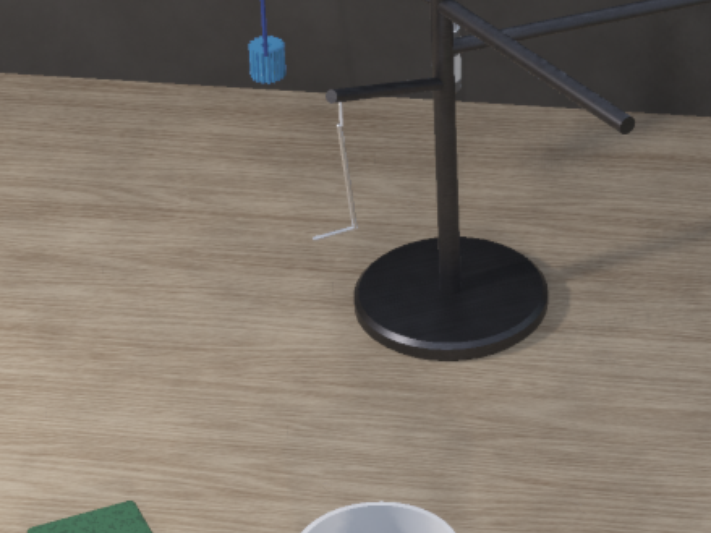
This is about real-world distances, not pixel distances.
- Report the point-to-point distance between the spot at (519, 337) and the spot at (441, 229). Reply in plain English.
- 0.08 m
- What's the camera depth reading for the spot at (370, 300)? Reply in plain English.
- I'd estimate 2.46 m.
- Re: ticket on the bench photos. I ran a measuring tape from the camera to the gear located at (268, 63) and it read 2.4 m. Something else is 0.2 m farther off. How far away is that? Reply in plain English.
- That comes to 2.6 m.
